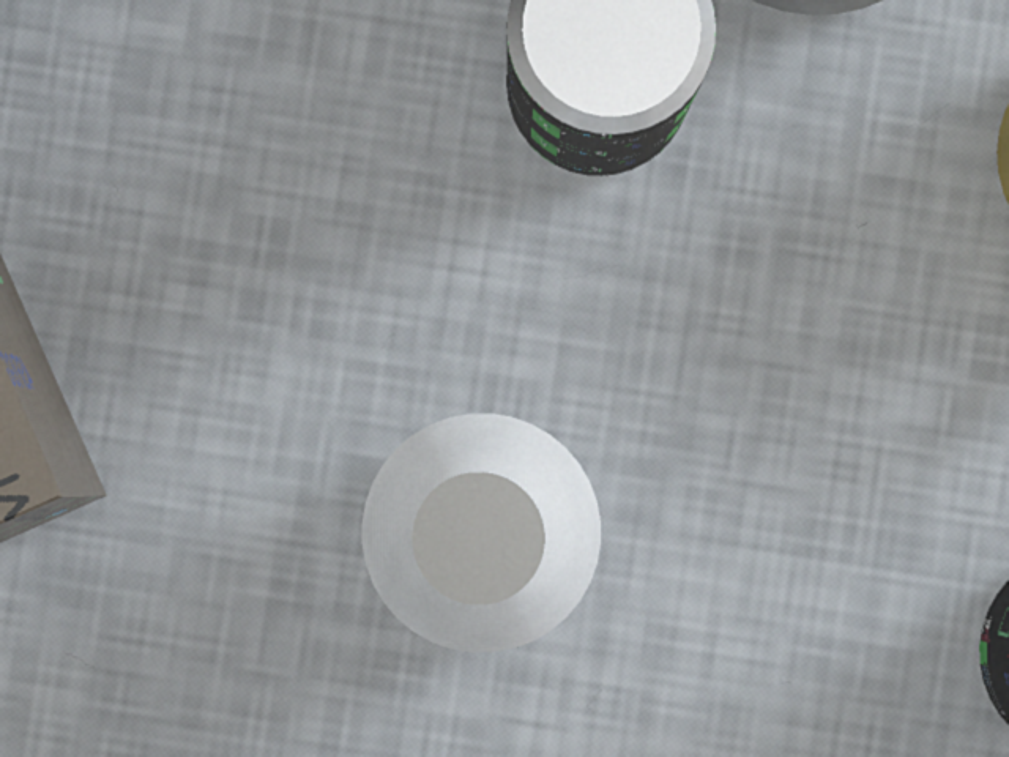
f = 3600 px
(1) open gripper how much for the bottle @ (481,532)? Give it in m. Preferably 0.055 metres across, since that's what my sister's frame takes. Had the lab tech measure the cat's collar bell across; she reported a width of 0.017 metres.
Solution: Just about 0.059 metres.
